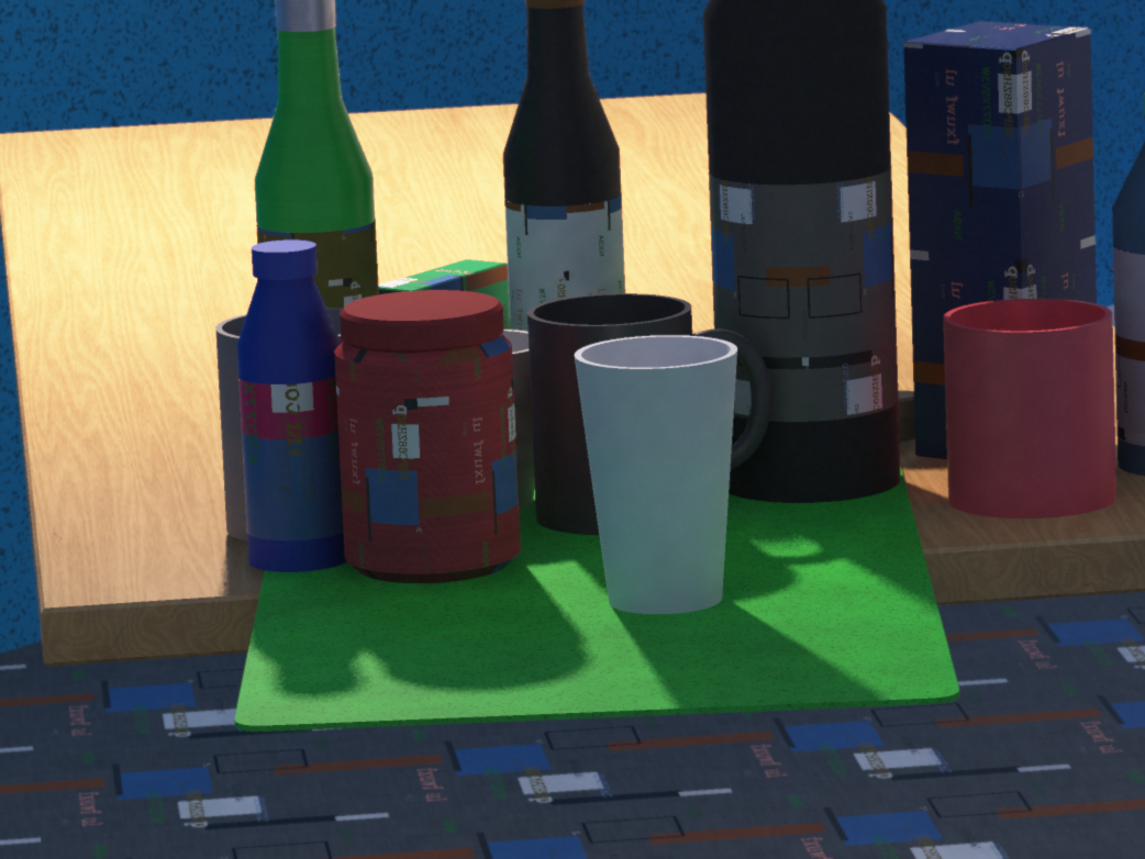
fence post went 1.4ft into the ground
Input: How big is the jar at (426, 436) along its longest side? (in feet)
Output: It comes to about 0.4ft.
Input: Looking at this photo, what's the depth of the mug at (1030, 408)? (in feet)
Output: The depth is 9.1ft.
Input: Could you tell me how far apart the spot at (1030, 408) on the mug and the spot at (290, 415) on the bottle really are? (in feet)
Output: It comes to 1.1ft.
